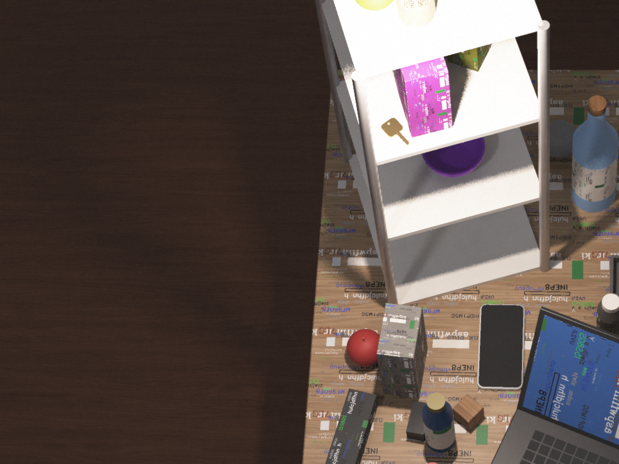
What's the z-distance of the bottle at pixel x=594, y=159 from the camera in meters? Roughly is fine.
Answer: That's 3.3 m.
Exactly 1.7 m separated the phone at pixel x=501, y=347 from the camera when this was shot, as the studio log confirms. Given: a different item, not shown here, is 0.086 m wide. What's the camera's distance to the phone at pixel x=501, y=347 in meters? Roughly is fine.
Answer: According to the information above, 1.7 m.
